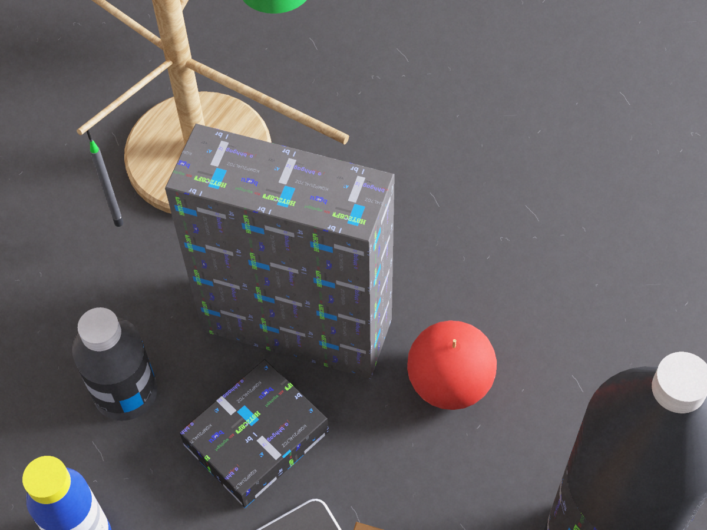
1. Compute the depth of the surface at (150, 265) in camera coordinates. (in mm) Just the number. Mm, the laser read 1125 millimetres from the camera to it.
1125
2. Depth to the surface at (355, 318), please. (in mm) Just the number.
976
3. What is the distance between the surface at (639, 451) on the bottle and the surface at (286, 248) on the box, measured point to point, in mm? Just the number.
304
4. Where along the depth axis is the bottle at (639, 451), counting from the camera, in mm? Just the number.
744
